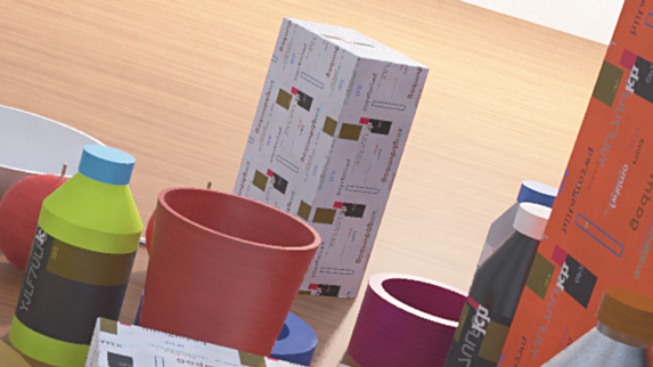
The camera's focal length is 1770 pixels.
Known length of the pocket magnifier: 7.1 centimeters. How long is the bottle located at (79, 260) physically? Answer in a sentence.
The true length of the bottle located at (79, 260), not its pixel size, is 12.5 centimeters.
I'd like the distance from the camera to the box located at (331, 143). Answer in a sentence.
Along the camera's viewing axis, the box located at (331, 143) is 120.8 centimeters out.
